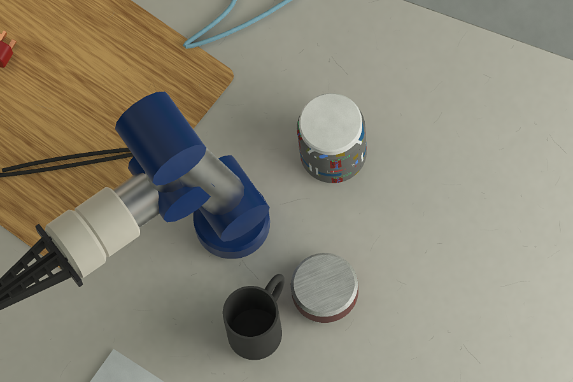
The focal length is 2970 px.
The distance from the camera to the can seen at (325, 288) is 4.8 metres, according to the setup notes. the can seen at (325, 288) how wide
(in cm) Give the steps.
Distance ~ 480.0 cm (as stated)
Edge pixels: (291, 287), (358, 287)
Size in the image = 358 - 291 = 67 px
Real size = distance * size in the image / focal length = 480.0 * 67 / 2970 = 10.8 cm
